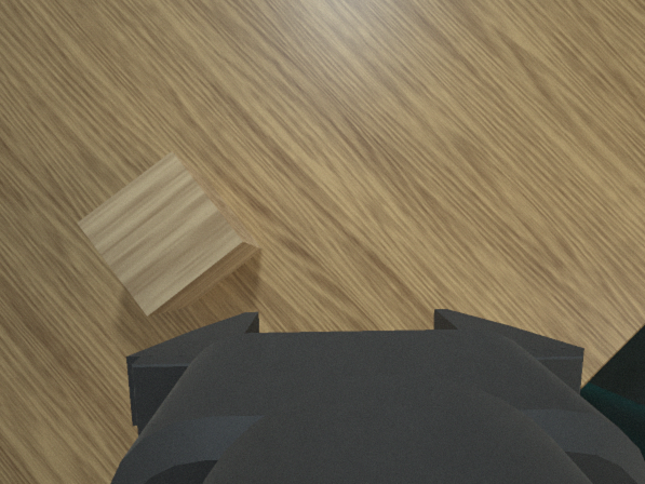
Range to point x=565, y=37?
10.4 in
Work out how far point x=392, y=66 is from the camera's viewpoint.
10.4 in
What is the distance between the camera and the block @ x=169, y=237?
7.8 in
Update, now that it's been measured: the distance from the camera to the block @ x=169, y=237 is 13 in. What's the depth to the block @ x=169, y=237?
13 in
